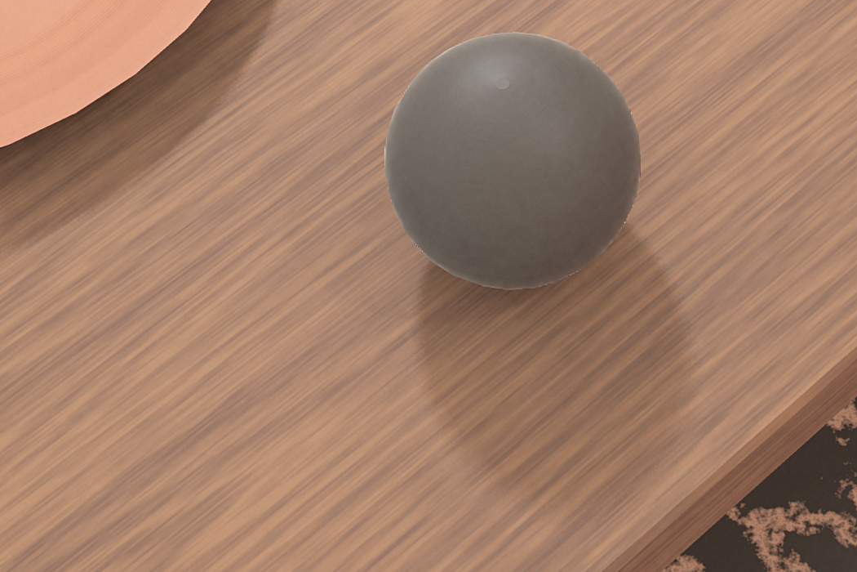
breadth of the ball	65 mm.
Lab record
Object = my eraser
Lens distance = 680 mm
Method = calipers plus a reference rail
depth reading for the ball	420 mm.
